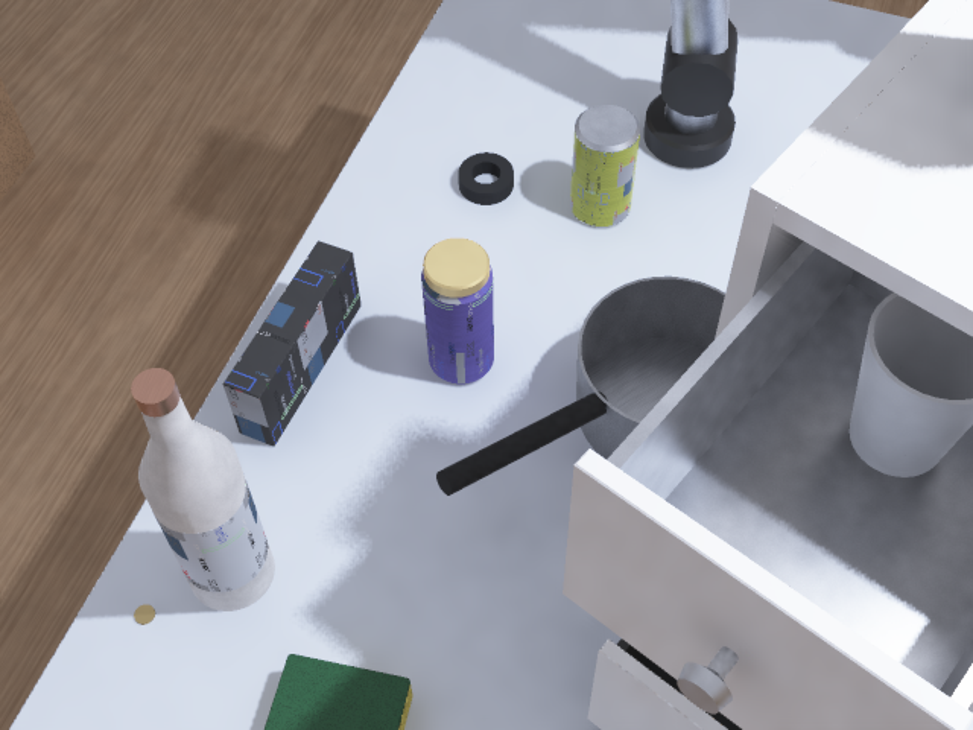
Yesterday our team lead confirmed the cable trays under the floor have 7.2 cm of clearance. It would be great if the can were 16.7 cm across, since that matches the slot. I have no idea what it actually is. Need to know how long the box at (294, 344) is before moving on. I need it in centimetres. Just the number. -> 20
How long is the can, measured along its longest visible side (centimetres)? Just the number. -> 12.9
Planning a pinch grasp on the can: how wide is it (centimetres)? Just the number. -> 6.3
